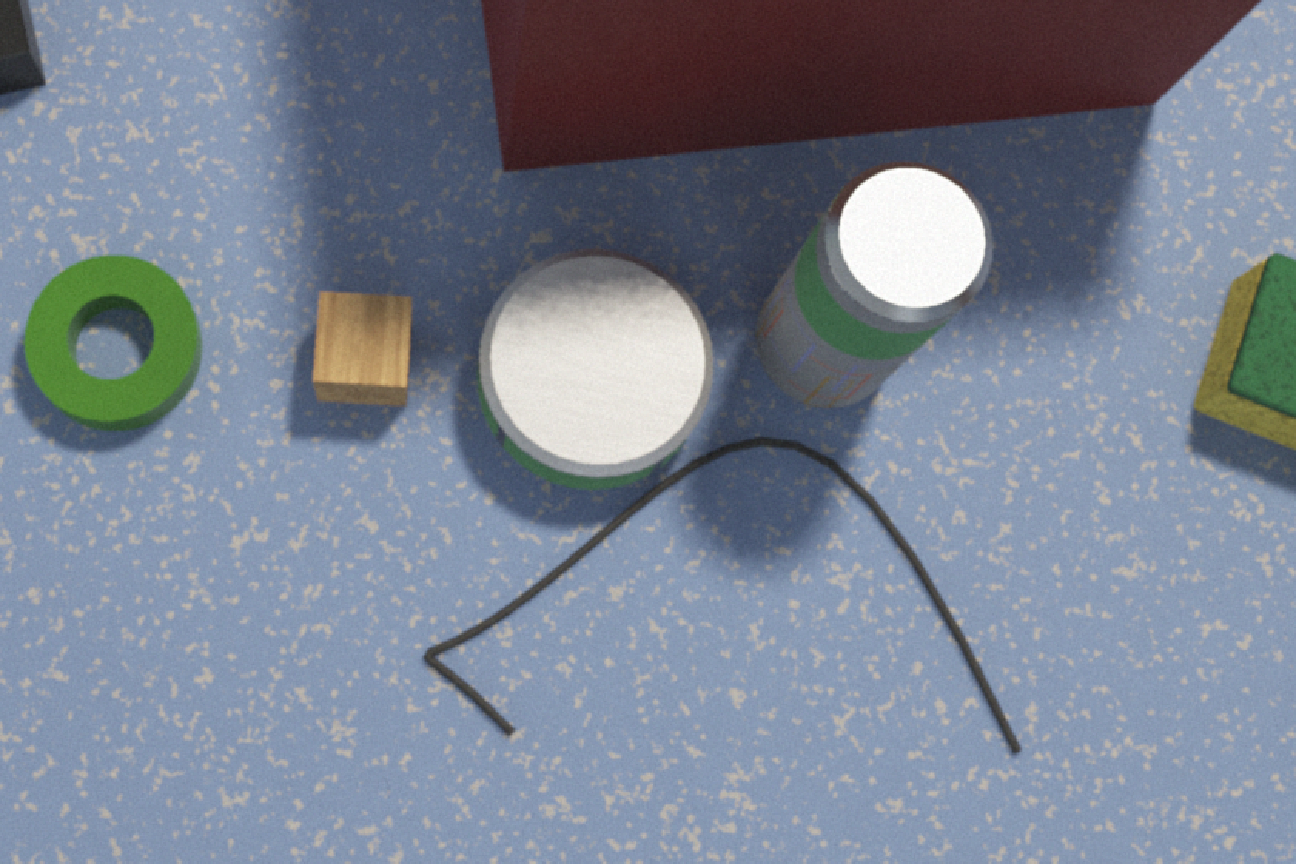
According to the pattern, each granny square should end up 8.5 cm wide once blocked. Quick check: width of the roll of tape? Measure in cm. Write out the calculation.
Depth: about 69.3 cm
Edge pixels: (36, 382), (190, 305)
Size in pixels = sqrt((190 - 36)^2 + (382 - 305)^2) = 172 px
Focal length: about 1890 px
Actual size = depth * size in pixels / focal length = 69.3 * 172 / 1890 = 6.3 cm
